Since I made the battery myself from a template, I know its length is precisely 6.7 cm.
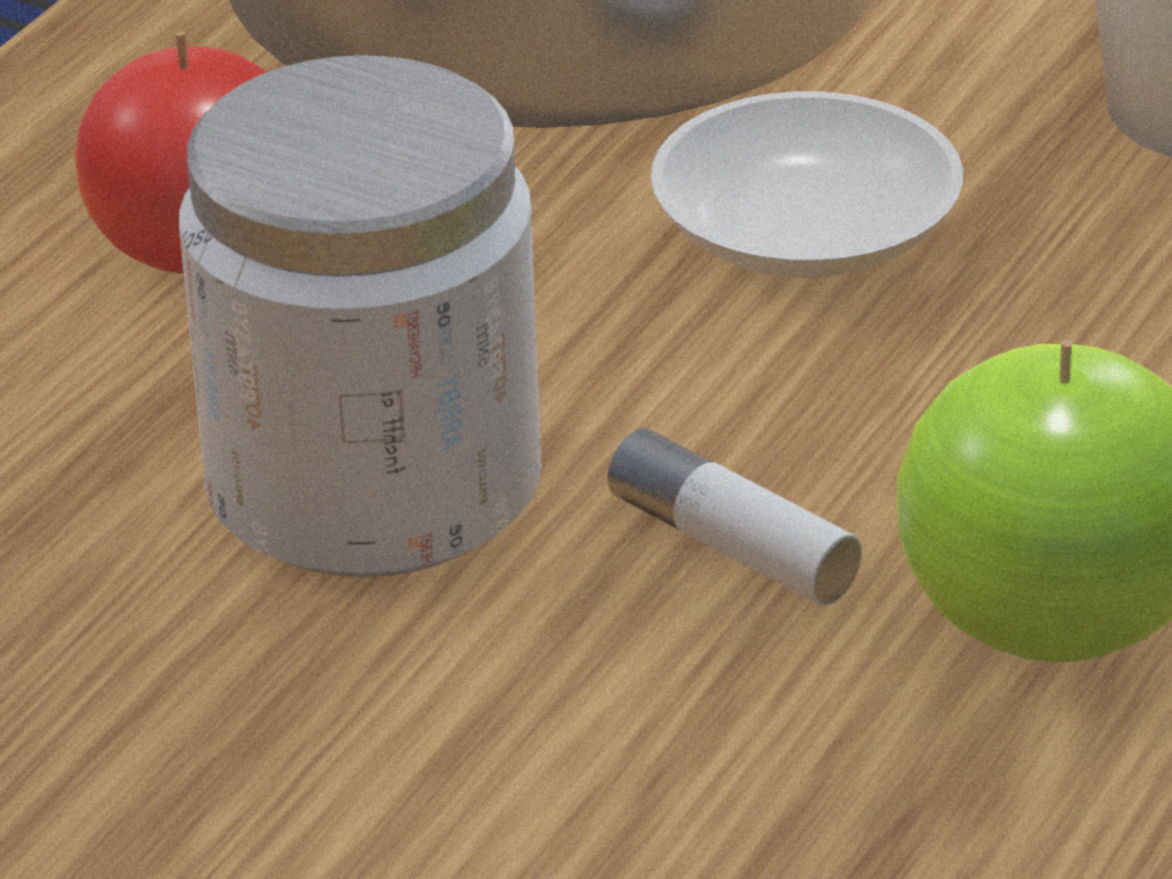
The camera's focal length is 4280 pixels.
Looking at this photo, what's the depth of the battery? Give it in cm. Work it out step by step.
Actual span = 6.7 cm (given)
Edge pixels: (614, 453), (854, 579)
Span in the image = √((854 − 614)² + (579 − 453)²) = 271 px
Distance from the camera = focal length × actual span ÷ span in the image = 4280 × 6.7 ÷ 271 = 105.8 cm
